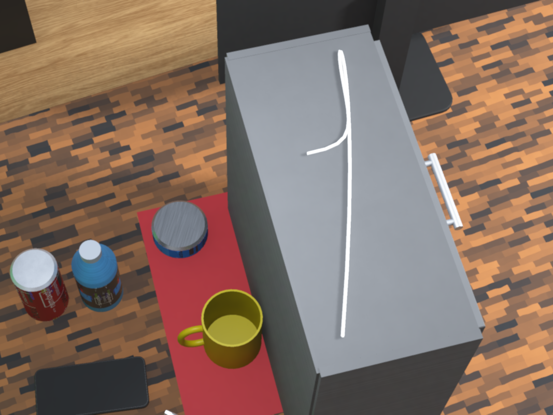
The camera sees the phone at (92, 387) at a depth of 1.6m.
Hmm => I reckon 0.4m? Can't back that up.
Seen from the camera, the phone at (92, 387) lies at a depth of 1.6m.
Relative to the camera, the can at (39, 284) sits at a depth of 1.5m.
